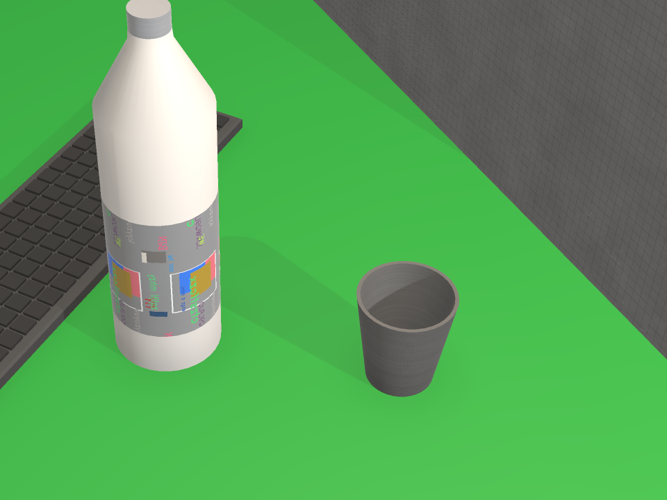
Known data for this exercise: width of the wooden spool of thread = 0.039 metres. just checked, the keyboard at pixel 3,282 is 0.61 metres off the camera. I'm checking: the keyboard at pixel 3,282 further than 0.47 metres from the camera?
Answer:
yes
